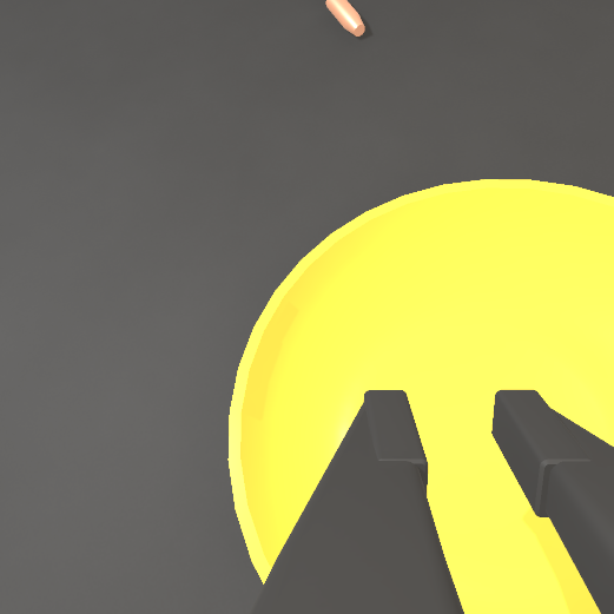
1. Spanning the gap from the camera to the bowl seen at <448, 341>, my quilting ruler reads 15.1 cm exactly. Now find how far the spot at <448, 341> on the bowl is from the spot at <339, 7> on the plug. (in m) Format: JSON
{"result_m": 0.136}
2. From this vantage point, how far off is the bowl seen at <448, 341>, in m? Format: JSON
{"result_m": 0.151}
